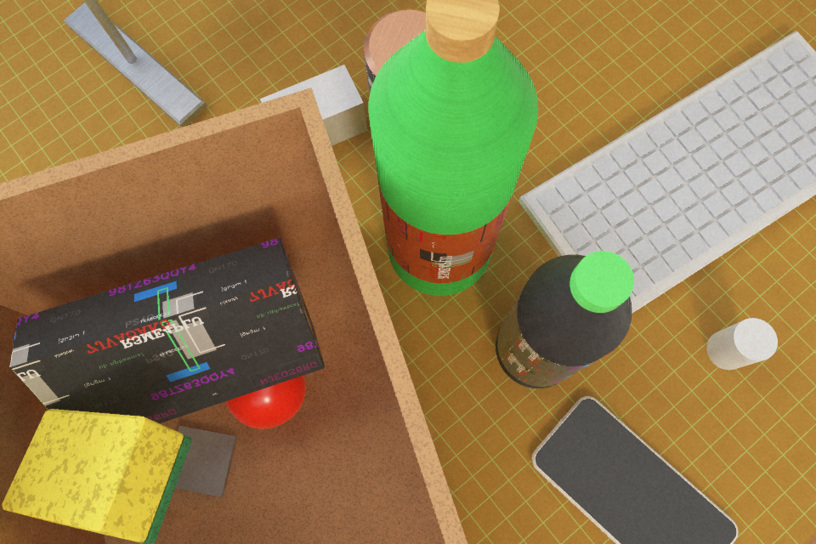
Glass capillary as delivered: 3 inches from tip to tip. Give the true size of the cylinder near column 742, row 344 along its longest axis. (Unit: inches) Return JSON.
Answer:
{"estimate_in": 2.1}
